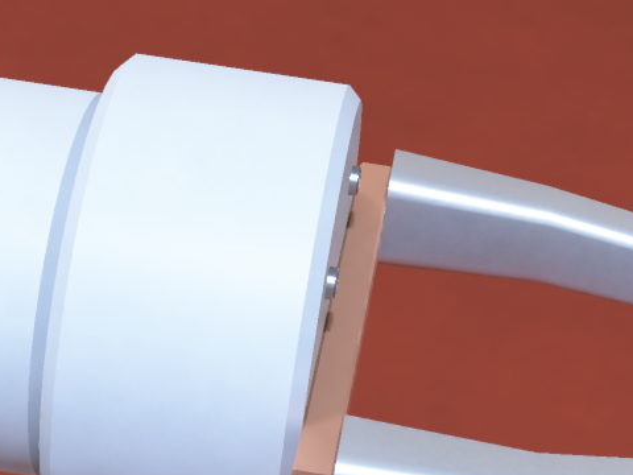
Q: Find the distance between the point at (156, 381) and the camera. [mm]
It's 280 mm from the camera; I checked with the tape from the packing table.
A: 280
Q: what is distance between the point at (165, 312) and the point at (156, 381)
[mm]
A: 10
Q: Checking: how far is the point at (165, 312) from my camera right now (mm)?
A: 279
